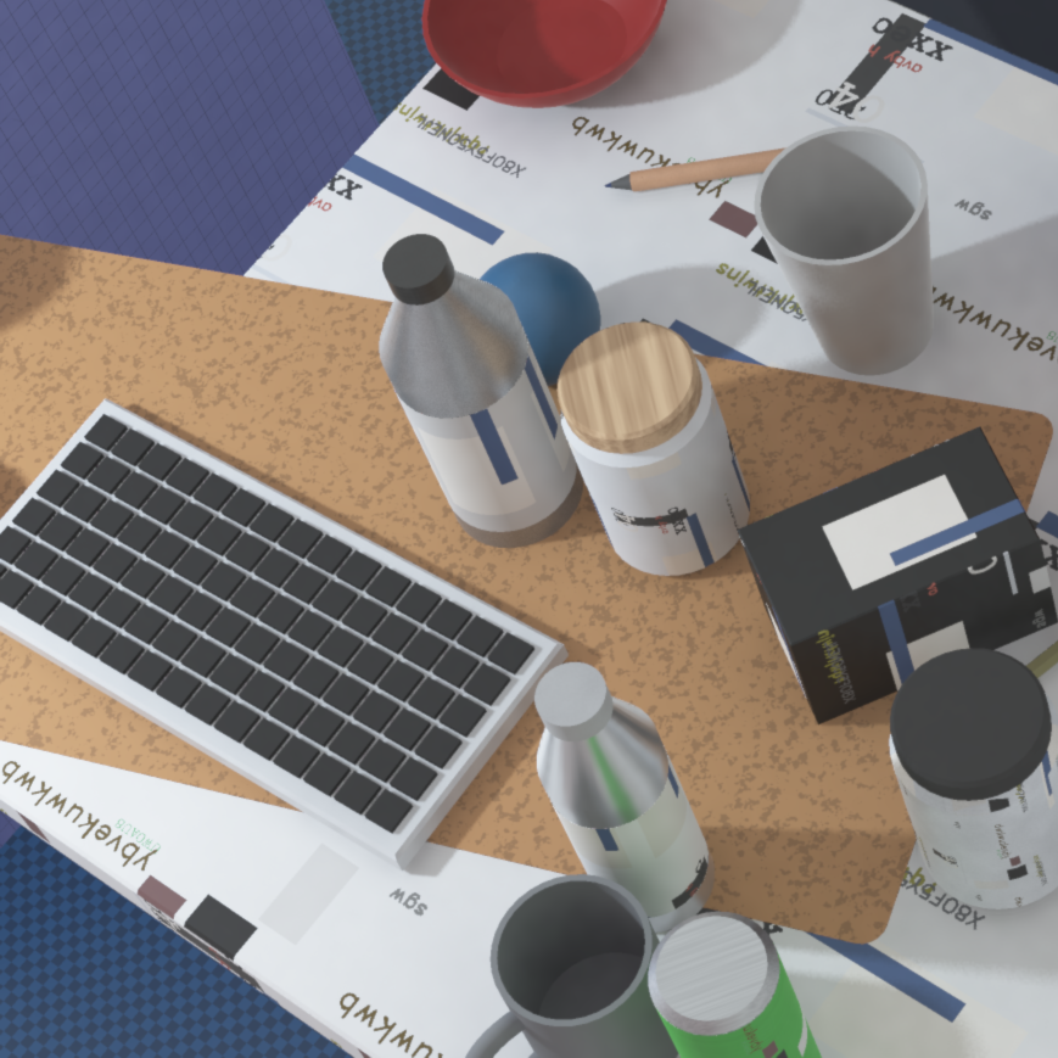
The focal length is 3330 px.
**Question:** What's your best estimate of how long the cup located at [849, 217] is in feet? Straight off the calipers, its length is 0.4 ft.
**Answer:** 0.4 ft

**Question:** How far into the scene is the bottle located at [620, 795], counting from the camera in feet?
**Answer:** ~4.5 ft

